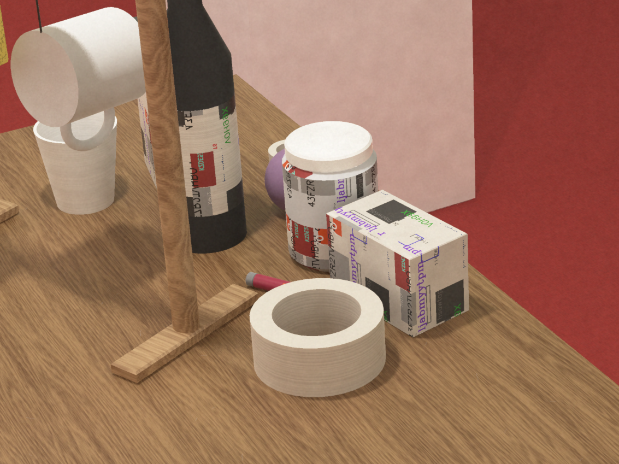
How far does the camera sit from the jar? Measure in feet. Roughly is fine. about 5 feet
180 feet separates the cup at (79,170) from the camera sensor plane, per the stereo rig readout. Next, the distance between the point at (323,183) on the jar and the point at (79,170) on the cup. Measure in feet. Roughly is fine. about 1 foot
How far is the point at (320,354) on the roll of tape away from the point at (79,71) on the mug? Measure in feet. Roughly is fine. about 1 foot
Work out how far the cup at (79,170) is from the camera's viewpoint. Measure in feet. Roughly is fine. It looks closer to 6 feet, so I'd double-check that 180 feet.
